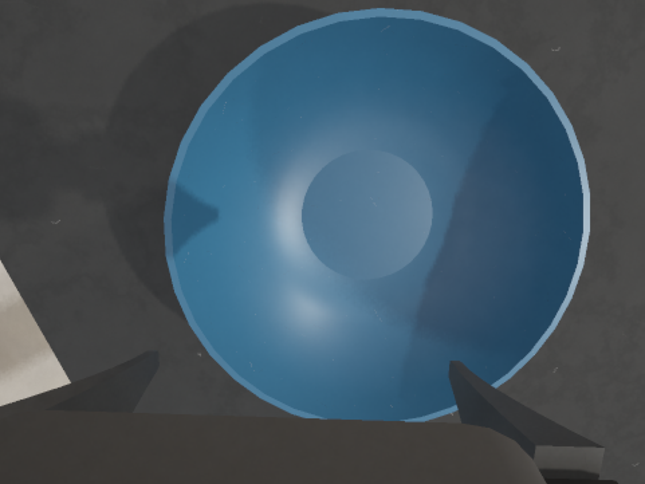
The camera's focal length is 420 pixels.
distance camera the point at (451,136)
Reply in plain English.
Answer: Seen from the camera, the point at (451,136) lies at a depth of 21.9 cm.
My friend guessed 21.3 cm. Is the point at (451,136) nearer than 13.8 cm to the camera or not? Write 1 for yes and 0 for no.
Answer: 0
